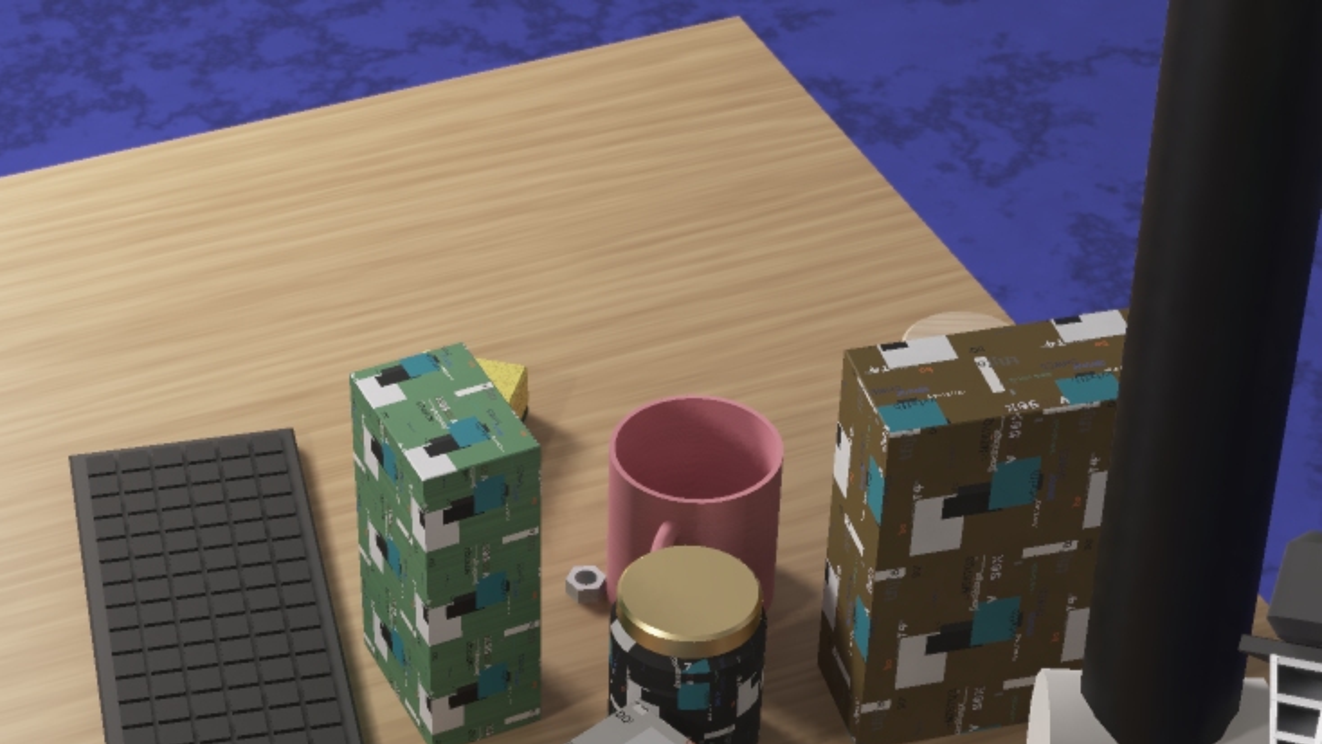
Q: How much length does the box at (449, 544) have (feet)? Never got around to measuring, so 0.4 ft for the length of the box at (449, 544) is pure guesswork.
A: 0.7 ft
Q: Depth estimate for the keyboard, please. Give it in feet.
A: 5 ft
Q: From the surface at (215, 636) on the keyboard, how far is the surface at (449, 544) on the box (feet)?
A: 0.6 ft
